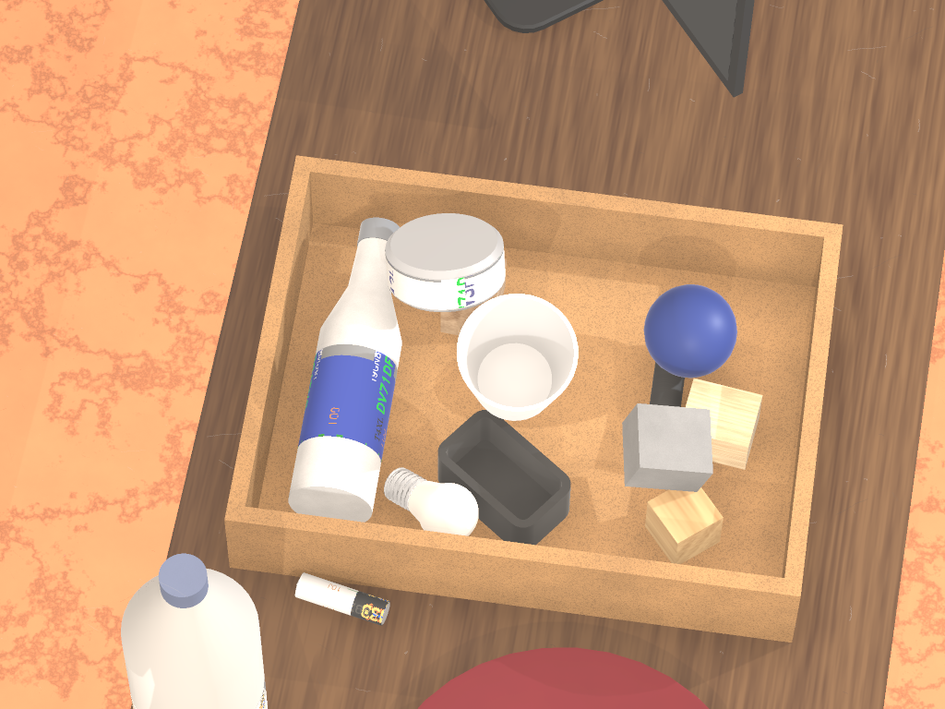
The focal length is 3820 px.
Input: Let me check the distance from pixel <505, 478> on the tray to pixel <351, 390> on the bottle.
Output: Going straight from pixel <505, 478> on the tray to pixel <351, 390> on the bottle covers 0.13 m.
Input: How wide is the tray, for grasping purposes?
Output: The tray has a width of 0.06 m.
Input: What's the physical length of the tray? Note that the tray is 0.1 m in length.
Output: The span of the tray along its longest direction is 0.1 m.
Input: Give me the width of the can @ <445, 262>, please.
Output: Edge to edge, the can @ <445, 262> spans 0.09 m.
